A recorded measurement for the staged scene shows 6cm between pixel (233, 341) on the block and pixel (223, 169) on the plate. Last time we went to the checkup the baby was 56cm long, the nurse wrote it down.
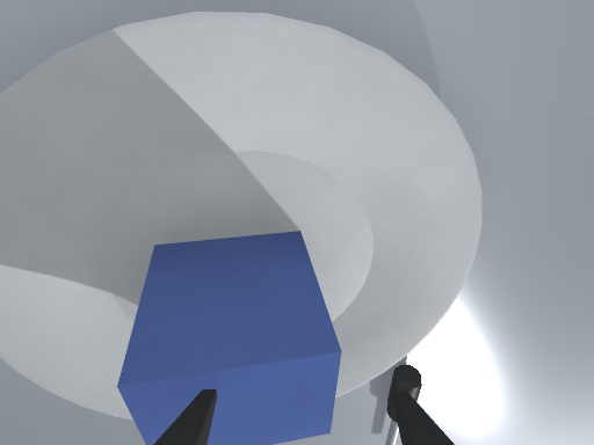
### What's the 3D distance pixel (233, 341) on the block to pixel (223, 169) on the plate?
6cm

